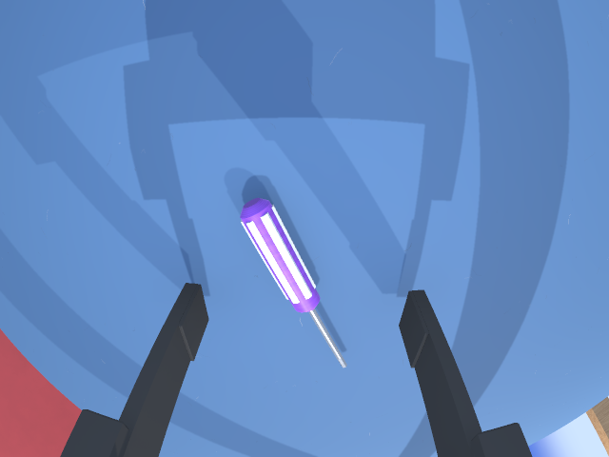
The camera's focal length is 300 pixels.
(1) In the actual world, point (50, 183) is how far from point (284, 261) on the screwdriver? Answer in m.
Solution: 0.136 m
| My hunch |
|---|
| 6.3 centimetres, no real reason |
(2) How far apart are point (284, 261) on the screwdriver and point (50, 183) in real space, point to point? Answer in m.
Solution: 0.136 m
